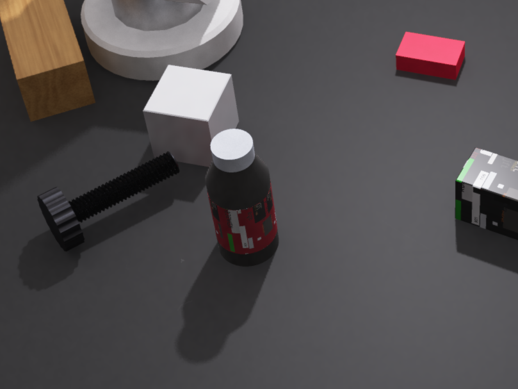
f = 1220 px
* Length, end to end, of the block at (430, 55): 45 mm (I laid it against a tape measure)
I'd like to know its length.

45 mm

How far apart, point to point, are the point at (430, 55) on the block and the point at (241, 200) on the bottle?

About 208 mm

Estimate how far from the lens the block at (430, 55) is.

About 836 mm

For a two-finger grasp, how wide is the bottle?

About 36 mm

